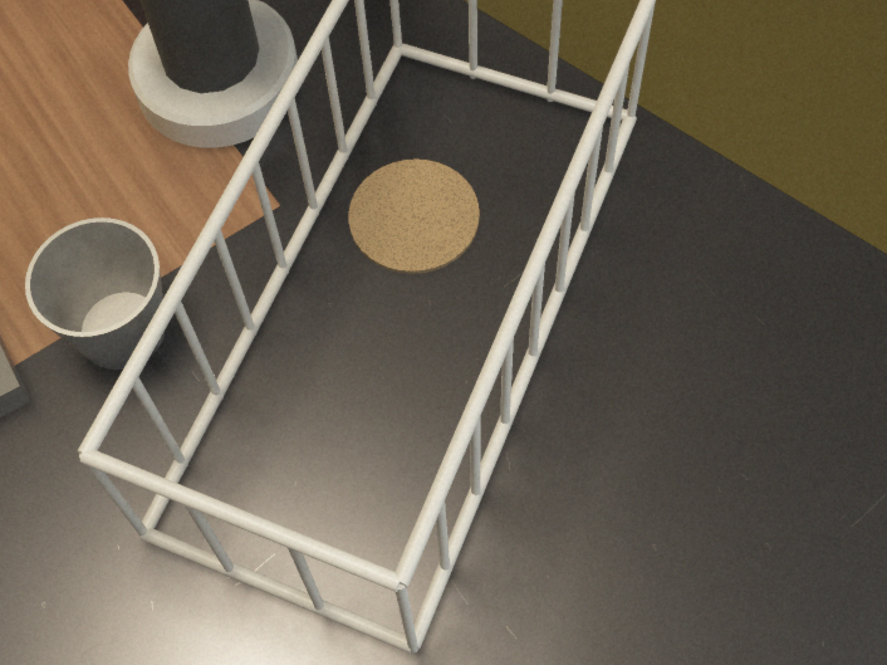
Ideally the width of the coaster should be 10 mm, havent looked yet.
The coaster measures 90 mm across.
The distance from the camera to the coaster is 886 mm.
